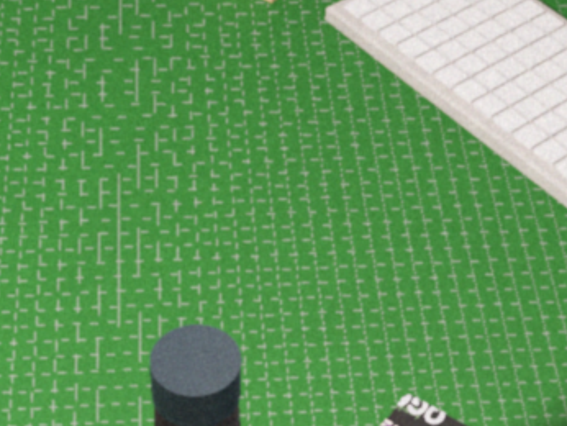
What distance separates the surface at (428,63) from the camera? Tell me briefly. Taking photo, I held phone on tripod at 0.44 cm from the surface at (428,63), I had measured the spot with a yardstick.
That 0.44 cm doesn't fit this picture. I'd estimate 106 cm.
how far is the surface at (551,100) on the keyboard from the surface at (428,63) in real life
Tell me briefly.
Roughly 8.9 cm in a straight line.
